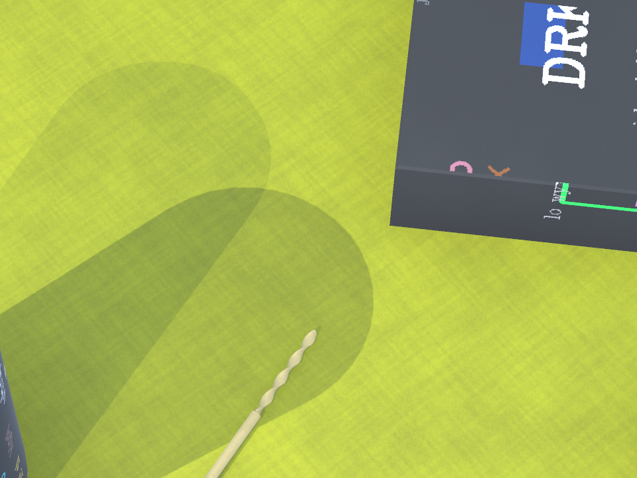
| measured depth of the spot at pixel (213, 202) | 0.68 metres |
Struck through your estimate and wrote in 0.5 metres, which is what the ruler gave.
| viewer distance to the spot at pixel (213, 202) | 0.5 metres |
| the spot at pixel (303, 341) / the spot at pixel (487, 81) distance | 0.07 metres |
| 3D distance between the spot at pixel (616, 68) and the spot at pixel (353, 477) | 0.11 metres |
